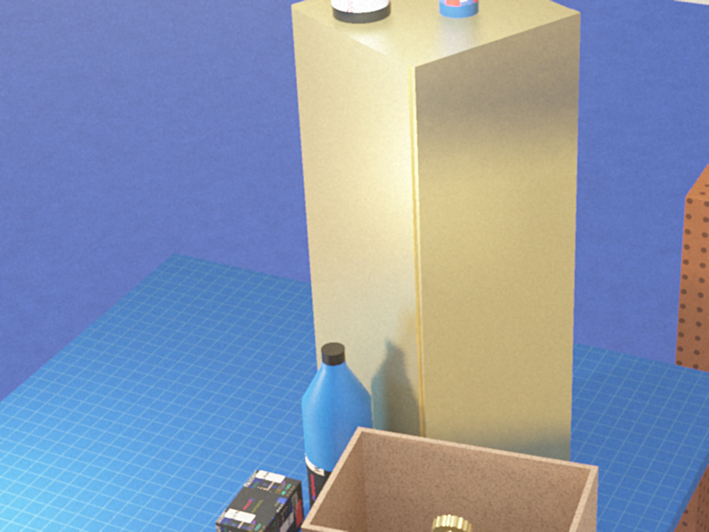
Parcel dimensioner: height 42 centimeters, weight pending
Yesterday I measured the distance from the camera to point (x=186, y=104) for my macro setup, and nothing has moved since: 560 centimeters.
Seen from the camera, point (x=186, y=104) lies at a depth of 560 centimeters.
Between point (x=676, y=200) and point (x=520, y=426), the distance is 285 centimeters.
